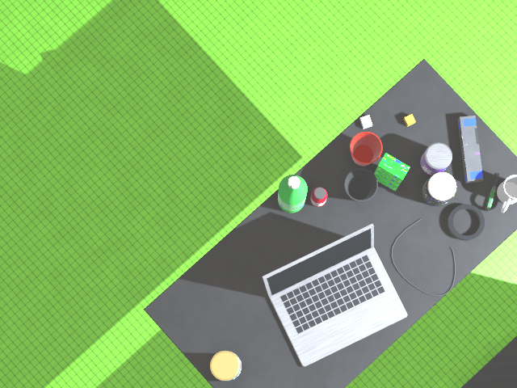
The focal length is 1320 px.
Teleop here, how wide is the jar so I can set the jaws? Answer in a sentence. The physical width of the jar comes out to 0.1m.
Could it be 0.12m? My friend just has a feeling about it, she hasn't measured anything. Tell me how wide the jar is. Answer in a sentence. The width across the jar works out to 0.1m.
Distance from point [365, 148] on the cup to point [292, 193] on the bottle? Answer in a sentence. In the real scene, point [292, 193] on the bottle and point [365, 148] on the cup are separated by 0.35m, point to point.
